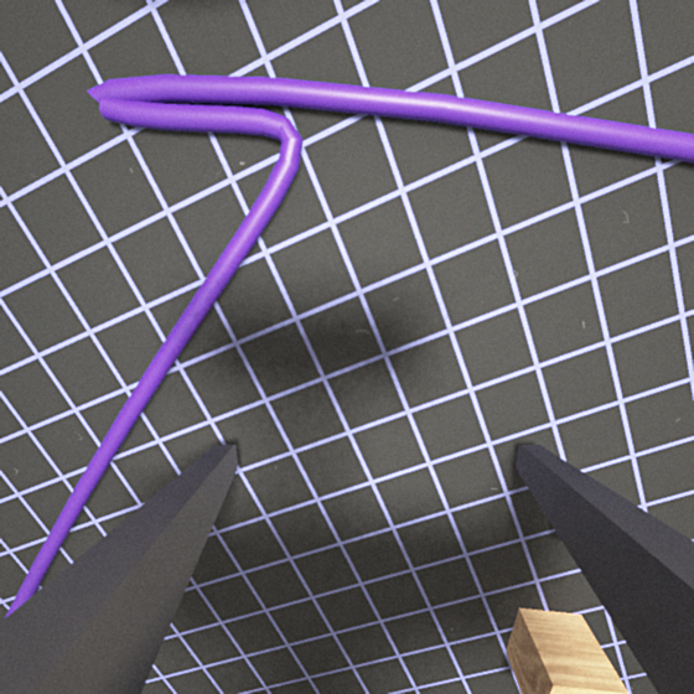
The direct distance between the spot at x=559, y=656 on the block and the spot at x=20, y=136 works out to 10.6 inches.
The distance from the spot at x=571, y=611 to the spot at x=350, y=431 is 5.3 inches.
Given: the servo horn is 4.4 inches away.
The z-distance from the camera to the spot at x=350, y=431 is 5.1 inches.
